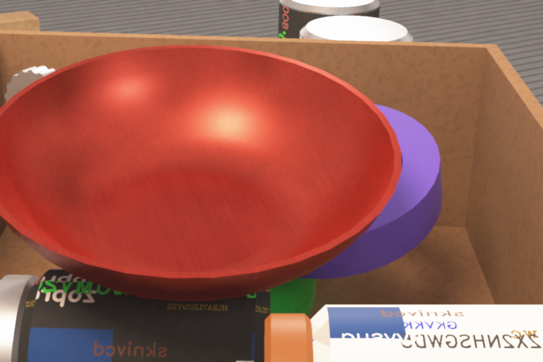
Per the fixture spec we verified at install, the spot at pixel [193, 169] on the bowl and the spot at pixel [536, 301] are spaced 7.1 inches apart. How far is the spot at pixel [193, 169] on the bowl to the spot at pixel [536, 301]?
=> 7.1 inches
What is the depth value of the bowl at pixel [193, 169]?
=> 19.6 inches
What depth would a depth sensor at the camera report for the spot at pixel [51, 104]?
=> 19 inches
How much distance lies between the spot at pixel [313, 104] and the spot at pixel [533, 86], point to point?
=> 129.3 inches
